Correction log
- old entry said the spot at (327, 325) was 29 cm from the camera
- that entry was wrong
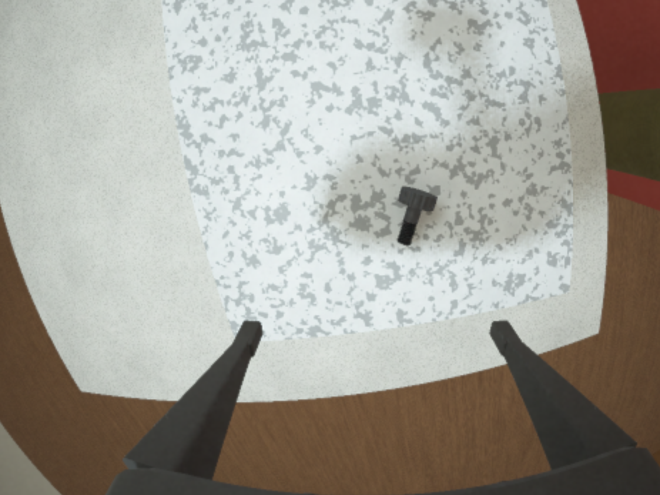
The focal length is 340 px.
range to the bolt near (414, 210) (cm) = 20.6
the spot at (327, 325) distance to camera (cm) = 26
